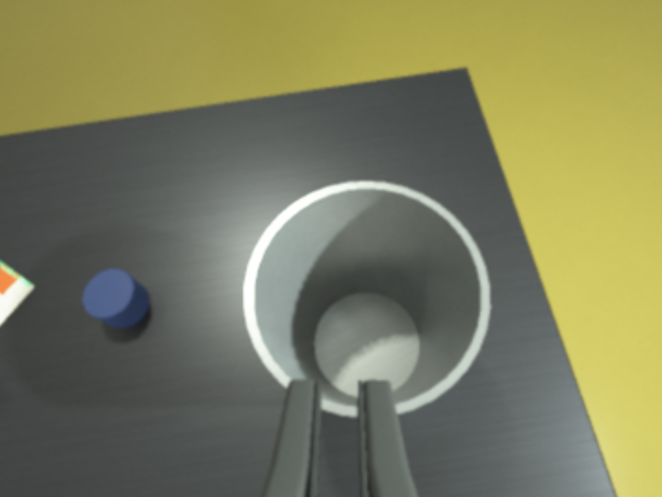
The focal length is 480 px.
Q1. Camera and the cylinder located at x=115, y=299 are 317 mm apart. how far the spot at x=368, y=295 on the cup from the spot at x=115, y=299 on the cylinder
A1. 166 mm.

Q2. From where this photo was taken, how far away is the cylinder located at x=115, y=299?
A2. 317 mm.

